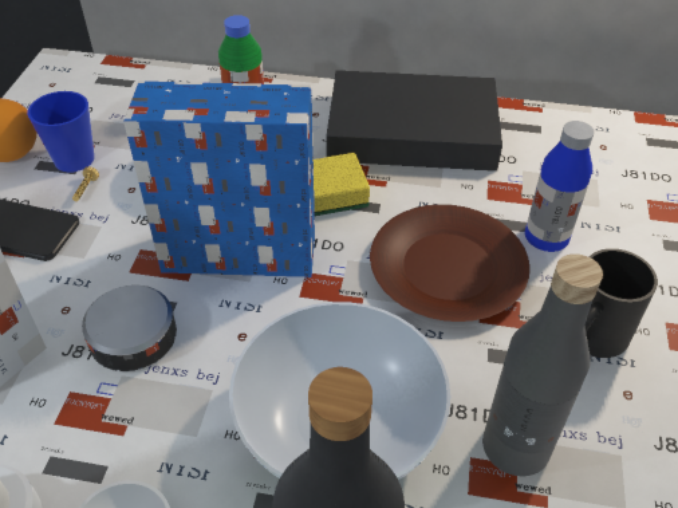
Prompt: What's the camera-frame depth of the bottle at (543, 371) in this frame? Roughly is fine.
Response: 54 centimeters

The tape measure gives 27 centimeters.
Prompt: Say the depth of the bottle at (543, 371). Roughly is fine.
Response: 27 centimeters

